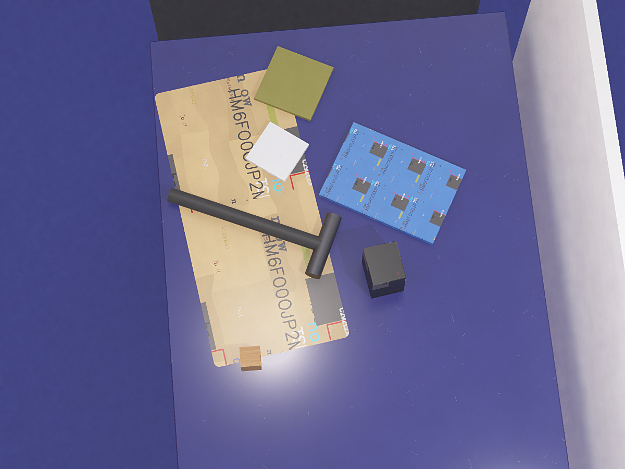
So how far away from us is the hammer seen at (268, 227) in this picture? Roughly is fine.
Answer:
Around 257cm.
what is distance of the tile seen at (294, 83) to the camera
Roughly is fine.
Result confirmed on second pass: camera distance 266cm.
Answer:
266cm.
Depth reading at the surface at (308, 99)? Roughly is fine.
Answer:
Around 265cm.
